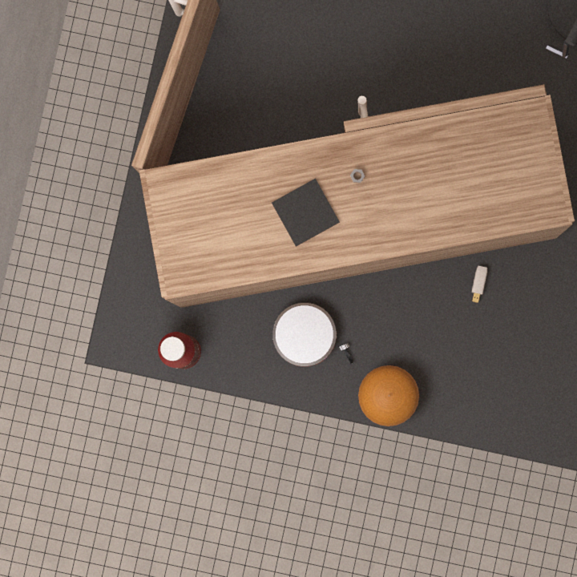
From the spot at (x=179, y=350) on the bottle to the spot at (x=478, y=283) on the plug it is 0.42m.
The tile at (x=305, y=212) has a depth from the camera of 2.34m.
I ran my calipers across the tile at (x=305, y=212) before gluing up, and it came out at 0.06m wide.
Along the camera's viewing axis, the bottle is 2.31m out.
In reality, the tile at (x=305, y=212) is 0.06m wide.
